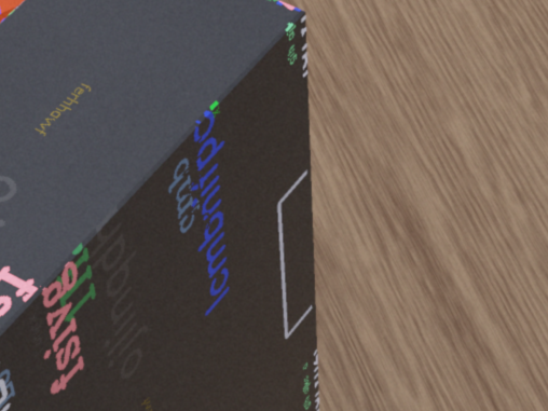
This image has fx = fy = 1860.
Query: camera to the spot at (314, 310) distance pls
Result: Measured from the camera, the spot at (314, 310) is 54.8 centimetres away.
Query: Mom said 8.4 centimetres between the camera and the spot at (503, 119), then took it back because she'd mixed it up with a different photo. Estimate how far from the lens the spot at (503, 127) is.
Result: The spot at (503, 127) has a depth from the camera of 174.8 centimetres.
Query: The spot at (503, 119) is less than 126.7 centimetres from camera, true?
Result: no
